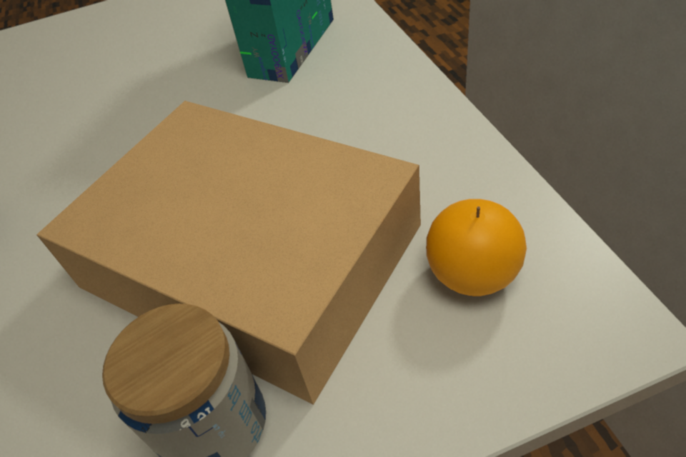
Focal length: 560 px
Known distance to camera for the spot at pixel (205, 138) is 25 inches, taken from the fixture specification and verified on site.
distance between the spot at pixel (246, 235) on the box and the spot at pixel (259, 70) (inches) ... 16.1
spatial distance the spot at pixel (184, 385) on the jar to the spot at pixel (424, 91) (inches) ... 21.8
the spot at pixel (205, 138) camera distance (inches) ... 25
